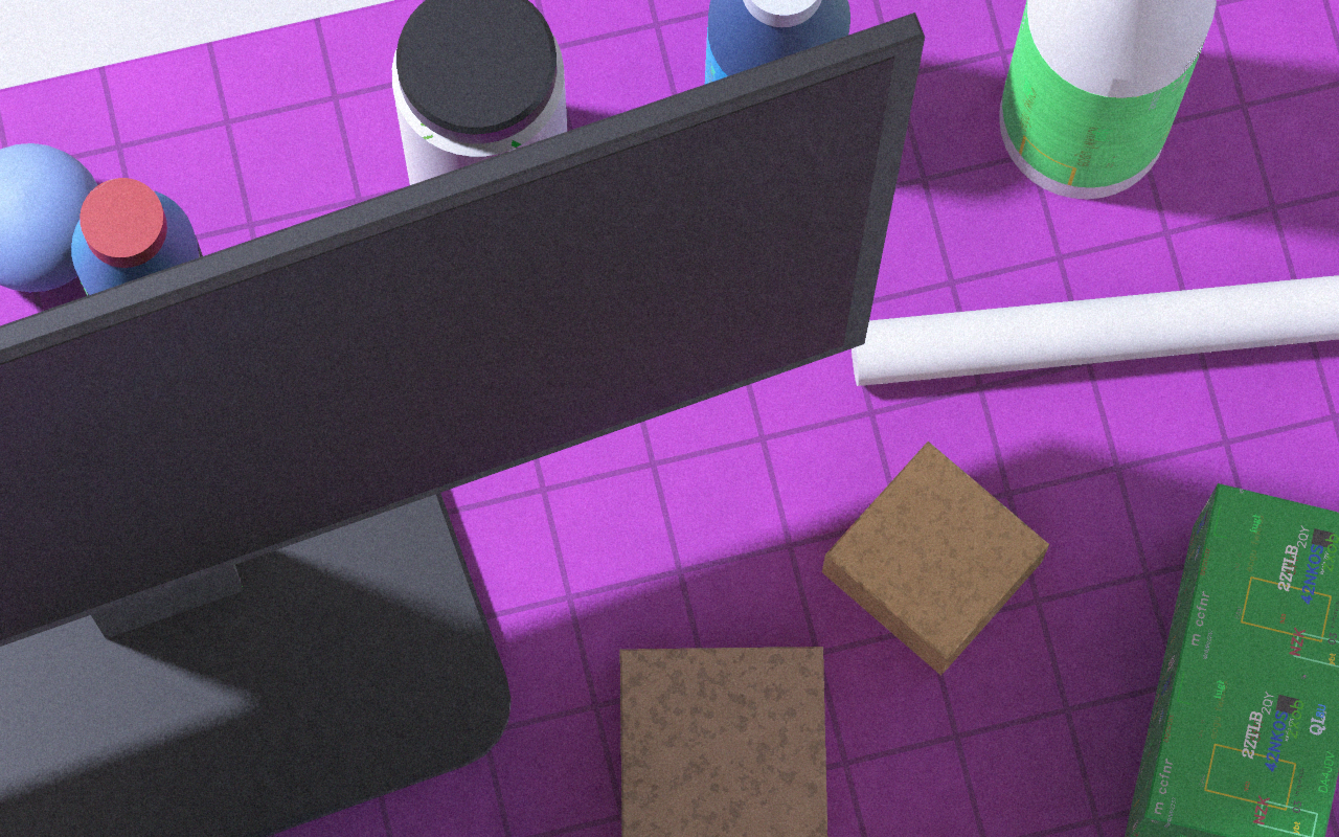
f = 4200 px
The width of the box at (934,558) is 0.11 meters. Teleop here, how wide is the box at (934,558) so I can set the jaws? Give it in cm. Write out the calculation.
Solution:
Real size = 11.0 cm (as stated)
There's nothing to calculate: the width is 11.0 cm.
